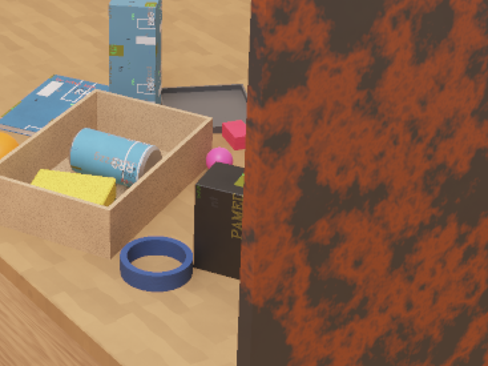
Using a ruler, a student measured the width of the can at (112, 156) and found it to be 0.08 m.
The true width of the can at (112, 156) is 0.08 m.
